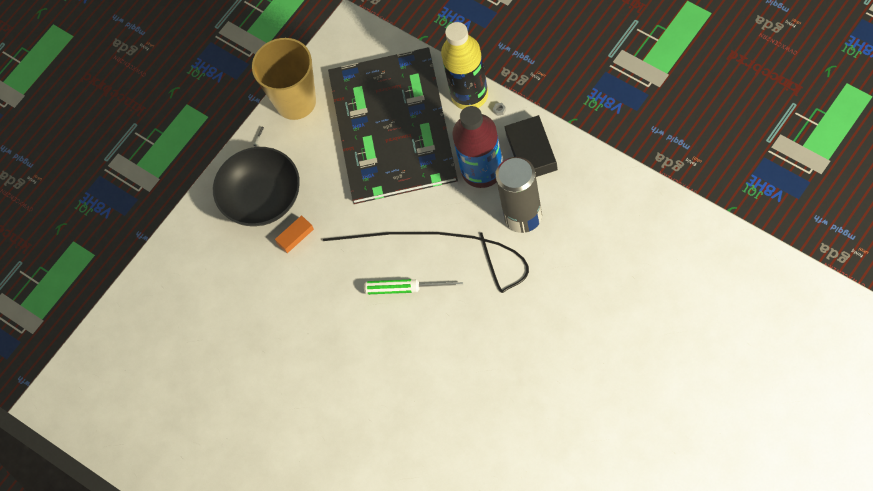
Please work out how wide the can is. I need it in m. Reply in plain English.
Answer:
Looks like 0.05m.
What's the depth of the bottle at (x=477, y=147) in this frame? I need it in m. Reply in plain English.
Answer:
It's about 2.71m away.
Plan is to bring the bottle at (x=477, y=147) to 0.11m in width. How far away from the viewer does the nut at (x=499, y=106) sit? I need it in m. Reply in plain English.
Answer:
It's roughly 2.86m from the lens.
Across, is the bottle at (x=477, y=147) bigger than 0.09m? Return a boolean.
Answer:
false
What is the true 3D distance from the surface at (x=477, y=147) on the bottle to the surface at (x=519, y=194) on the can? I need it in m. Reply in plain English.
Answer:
0.1m or so.
